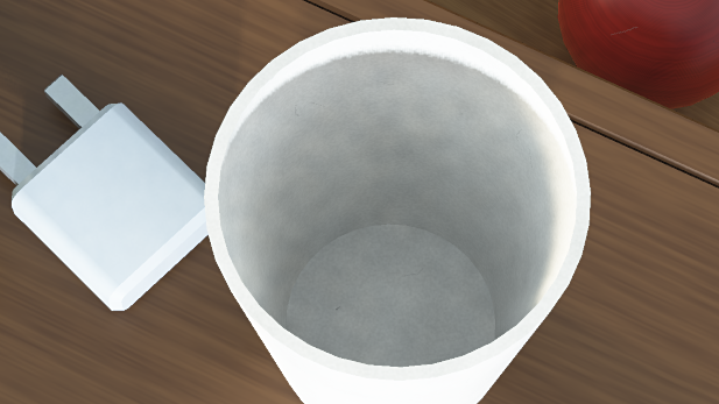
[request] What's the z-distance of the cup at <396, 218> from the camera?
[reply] 662mm.
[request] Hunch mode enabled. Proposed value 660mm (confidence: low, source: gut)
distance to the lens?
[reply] About 662mm from the camera.
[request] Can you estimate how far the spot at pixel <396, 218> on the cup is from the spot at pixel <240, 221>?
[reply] Approximately 78mm.
